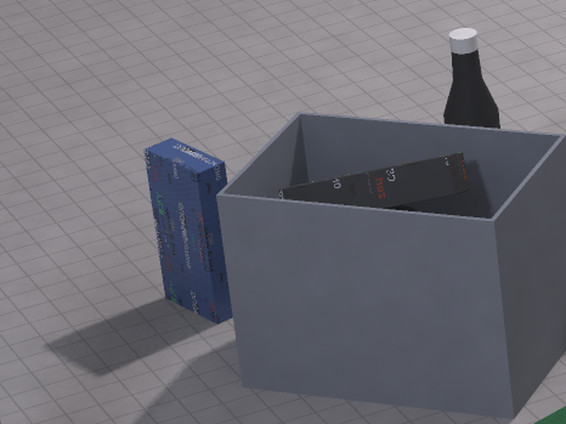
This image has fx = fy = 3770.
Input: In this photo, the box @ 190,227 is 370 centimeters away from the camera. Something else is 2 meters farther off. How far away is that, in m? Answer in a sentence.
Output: That comes to 5.7 meters.
